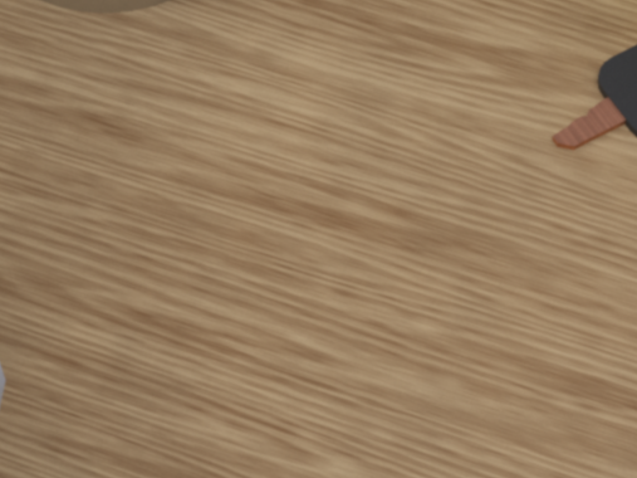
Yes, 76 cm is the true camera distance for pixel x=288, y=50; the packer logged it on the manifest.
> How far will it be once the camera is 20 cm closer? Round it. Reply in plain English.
It works out to 56 cm.
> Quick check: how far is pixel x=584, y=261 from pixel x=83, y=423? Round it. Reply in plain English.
The straight-line distance between pixel x=584, y=261 and pixel x=83, y=423 is 11 cm.
